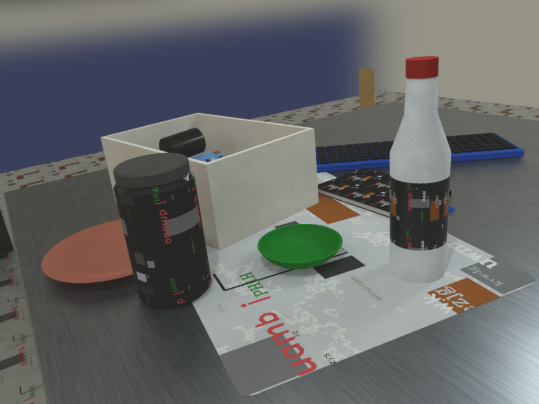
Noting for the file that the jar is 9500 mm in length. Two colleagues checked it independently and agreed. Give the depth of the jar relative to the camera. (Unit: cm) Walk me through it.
9500 mm can't be right, so I'll go by the picture.
True span ~ 16.5 cm
Opposite edges: (147, 155), (182, 305)
Apparent span = sqrt((182 - 147)**2 + (305 - 155)**2) = 154 px
Focal length ~ 470 px
Depth = focal length * true span / apparent span = 470 * 16.5 / 154 = 50.4 cm
